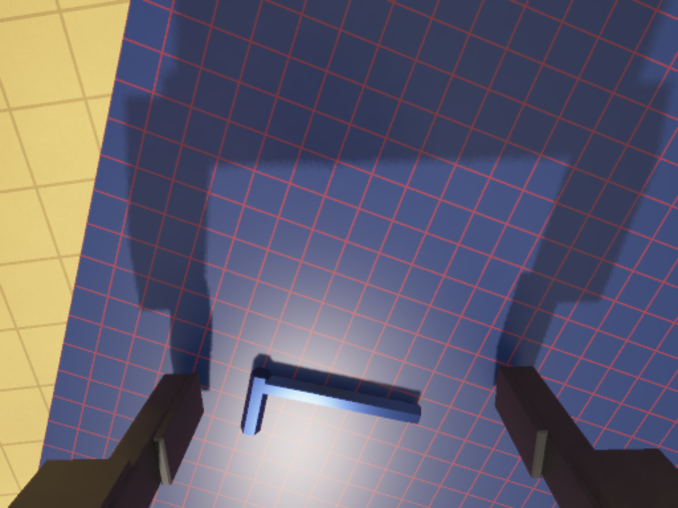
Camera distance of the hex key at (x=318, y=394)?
It's 13.1 cm away.
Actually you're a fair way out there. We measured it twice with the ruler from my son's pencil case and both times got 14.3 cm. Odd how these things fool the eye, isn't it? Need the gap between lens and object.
The answer is 14.3 cm.
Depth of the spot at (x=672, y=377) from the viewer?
14.7 cm from the camera.
